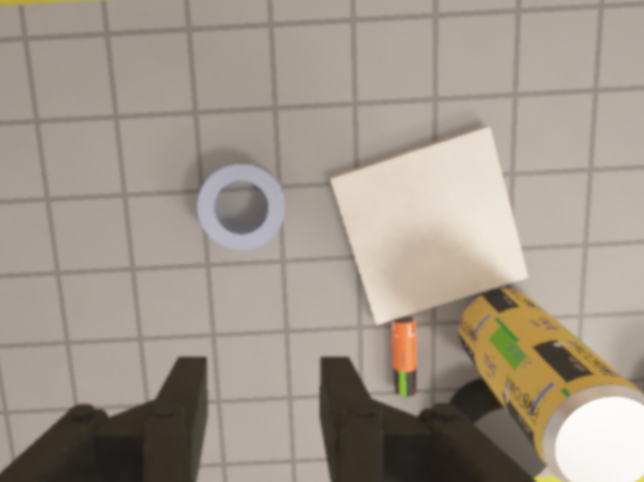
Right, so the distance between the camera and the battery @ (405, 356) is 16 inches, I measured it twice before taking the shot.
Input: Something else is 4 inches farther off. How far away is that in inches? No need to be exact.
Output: 20 inches.
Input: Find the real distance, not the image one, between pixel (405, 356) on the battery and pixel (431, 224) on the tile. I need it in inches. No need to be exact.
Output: 3 inches.
